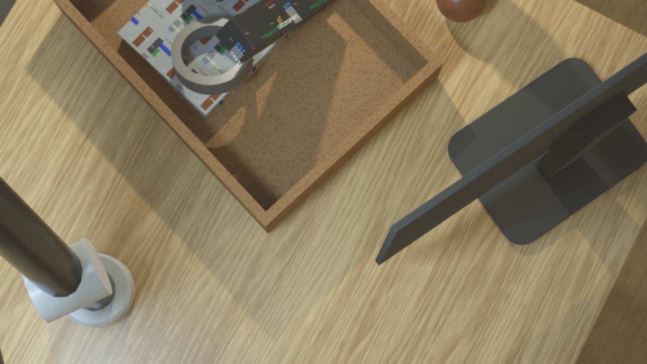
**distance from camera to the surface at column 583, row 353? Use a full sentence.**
Relative to the camera, the surface at column 583, row 353 sits at a depth of 7.6 feet.

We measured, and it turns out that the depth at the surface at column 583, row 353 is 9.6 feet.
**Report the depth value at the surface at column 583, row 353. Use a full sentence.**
The z-distance from the camera to the surface at column 583, row 353 is 9.6 feet.

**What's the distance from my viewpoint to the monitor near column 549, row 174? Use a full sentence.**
The depth of the monitor near column 549, row 174 is 6 feet.

